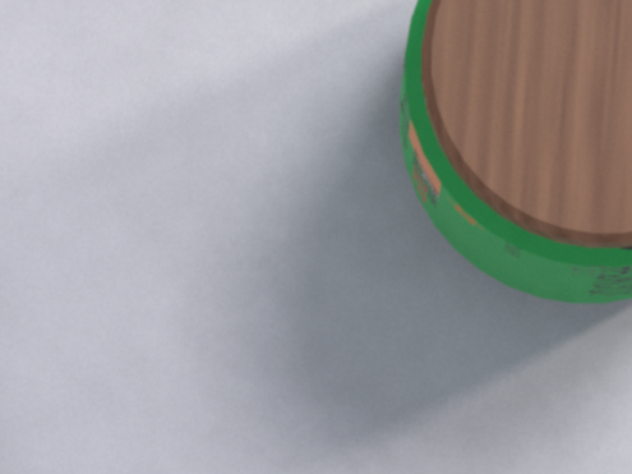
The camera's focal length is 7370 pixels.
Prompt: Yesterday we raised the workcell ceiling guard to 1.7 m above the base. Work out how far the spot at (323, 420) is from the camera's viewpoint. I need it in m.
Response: Around 1.71 m.

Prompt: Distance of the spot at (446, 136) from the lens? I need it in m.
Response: Around 1.6 m.

